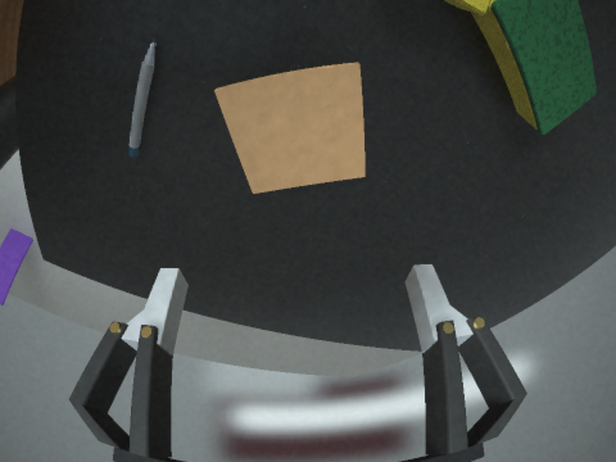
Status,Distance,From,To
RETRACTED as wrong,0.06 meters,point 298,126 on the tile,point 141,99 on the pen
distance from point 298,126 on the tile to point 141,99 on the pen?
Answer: 0.11 meters
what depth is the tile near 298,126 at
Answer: 0.18 meters
